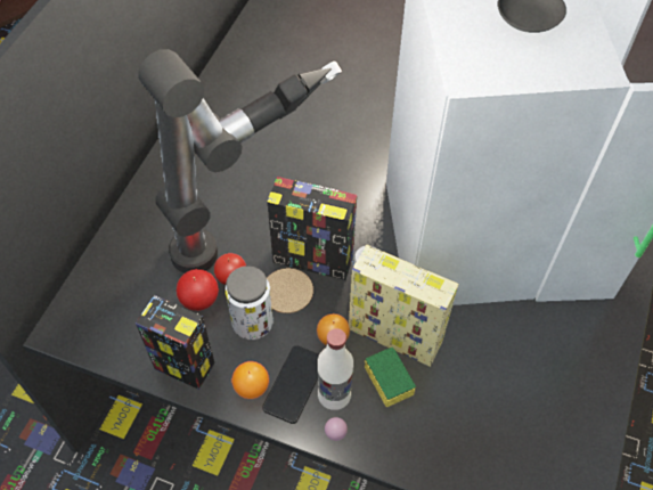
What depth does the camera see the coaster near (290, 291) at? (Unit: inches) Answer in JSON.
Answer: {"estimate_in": 61.8}
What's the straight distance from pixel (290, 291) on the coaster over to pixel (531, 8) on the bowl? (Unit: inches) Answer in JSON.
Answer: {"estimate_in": 27.6}
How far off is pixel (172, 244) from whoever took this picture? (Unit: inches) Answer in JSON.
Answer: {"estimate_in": 62.6}
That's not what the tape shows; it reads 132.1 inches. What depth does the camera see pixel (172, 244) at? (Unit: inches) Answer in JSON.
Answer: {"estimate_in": 132.1}
